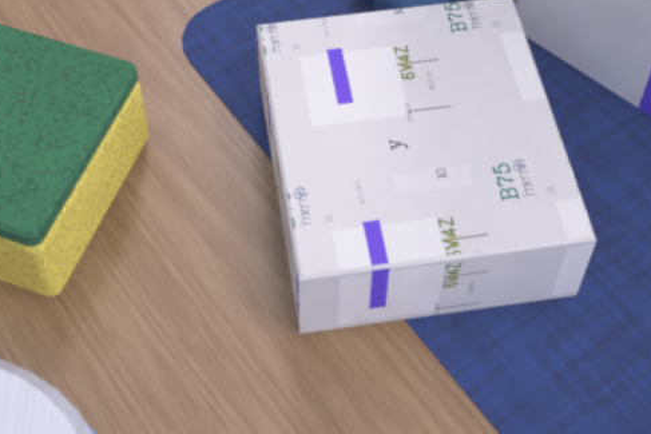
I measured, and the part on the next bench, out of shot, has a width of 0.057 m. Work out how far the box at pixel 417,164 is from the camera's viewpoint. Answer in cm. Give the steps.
Real size ≈ 7.0 cm
Edges: (276, 179), (560, 140)
Apparent size = sqrt((560 - 276)^2 + (179 - 140)^2) = 287 px
Focal length ≈ 1170 px
Depth = focal length * real size / apparent size = 1170 * 7.0 / 287 = 28.5 cm
